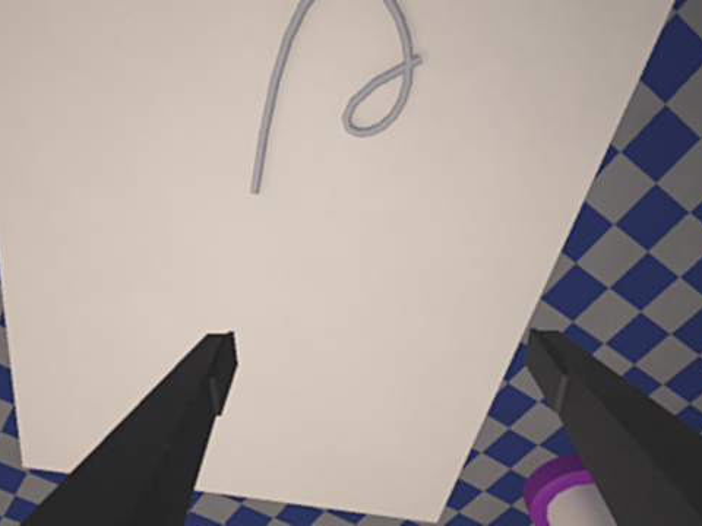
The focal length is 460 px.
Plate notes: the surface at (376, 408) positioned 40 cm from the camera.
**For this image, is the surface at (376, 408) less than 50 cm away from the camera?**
yes

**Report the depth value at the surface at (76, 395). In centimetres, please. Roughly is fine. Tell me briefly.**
The distance from the camera to the surface at (76, 395) is 39 cm.

